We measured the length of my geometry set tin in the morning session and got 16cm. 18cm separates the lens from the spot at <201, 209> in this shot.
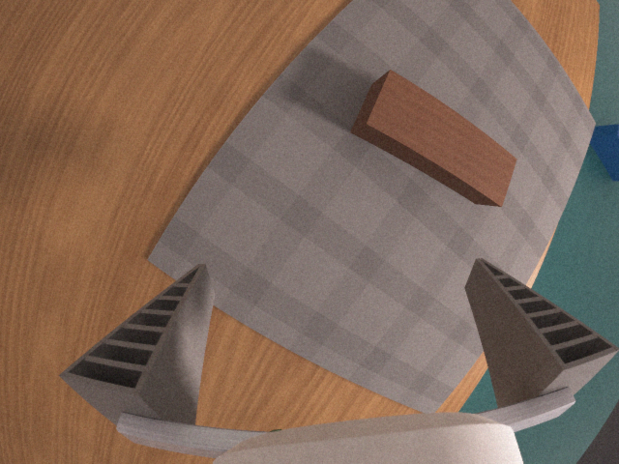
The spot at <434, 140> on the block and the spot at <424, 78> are 6cm apart.
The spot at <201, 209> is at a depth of 18cm.
